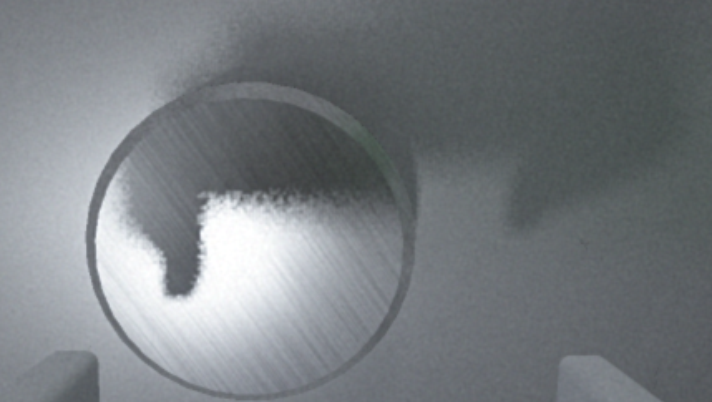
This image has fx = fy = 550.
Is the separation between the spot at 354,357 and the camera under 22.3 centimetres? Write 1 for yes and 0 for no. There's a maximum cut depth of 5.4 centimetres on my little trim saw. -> 1
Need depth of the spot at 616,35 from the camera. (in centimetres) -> around 17.2 centimetres
